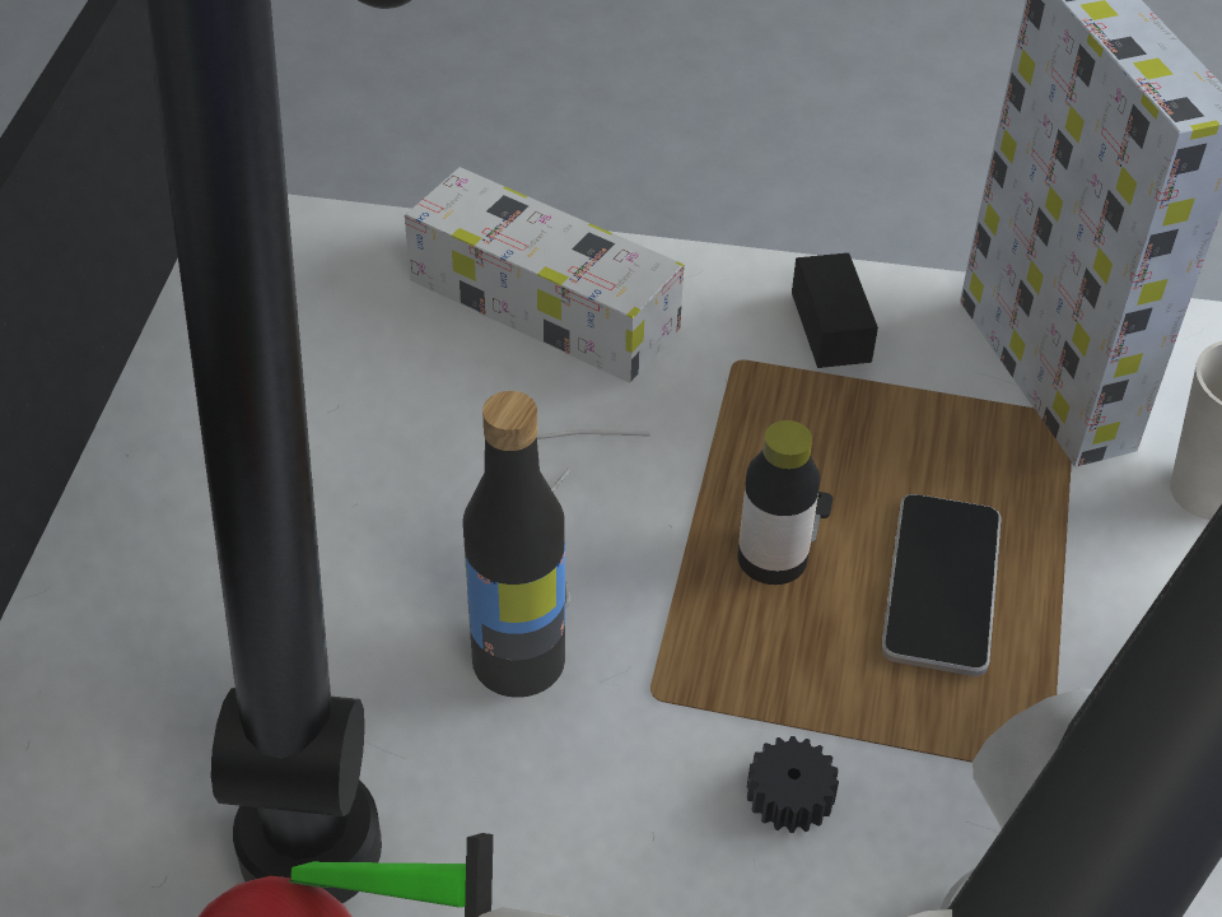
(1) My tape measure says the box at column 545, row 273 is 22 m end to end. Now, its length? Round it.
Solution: I think there's been a mix-up: it looks like 22 cm, not 22 m.
